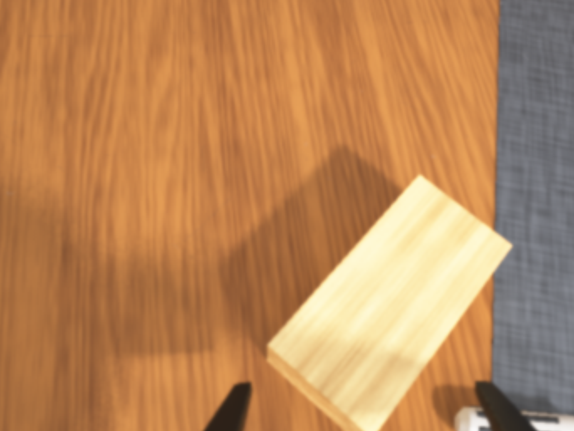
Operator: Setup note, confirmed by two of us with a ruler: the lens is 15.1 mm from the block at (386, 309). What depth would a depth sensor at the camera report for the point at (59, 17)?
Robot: 23.1 cm
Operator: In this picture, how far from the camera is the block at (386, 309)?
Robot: Roughly 15.1 cm. The 15.1 mm figure must have the wrong number or unit.
